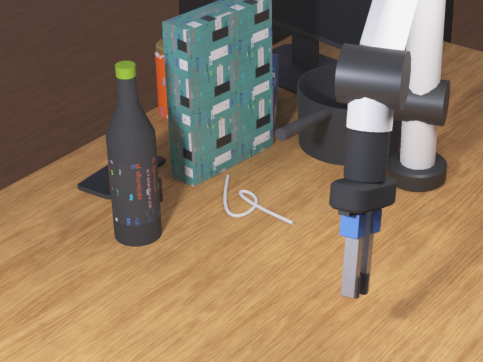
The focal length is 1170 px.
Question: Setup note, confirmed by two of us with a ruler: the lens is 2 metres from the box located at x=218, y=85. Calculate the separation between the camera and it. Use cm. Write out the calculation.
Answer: Depth ≈ 200.0 cm (given)
So the depth is 200.0 cm.
